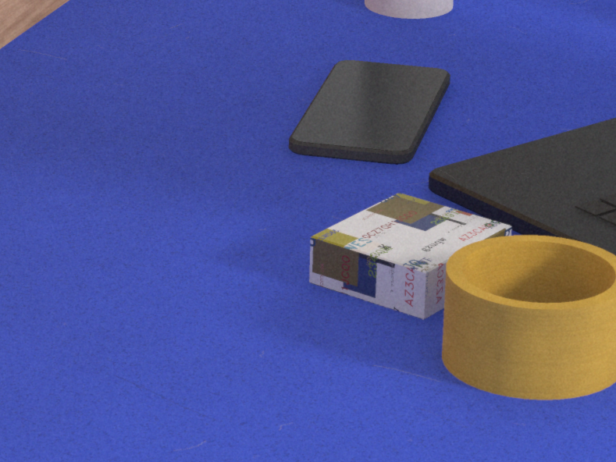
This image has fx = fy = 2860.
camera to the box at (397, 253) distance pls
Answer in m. 1.47
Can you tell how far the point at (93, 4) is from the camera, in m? 1.92
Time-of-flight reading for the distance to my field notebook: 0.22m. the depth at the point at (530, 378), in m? 1.38
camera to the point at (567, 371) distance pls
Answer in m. 1.38
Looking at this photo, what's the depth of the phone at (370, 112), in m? 1.72
